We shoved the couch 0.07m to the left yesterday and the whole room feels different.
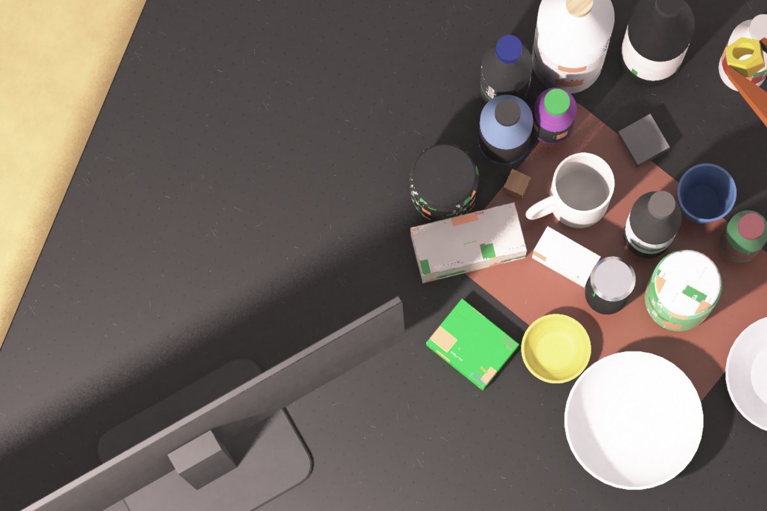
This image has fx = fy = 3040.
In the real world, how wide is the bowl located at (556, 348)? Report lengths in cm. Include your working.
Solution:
Depth ≈ 365.6 cm
Edges: (531, 324), (580, 373)
Apparent size = √((580 - 531)² + (373 - 324)²) = 69 px
Real size = depth · apparent size / focal length = 365.6 · 69 / 3040 = 8.3 cm
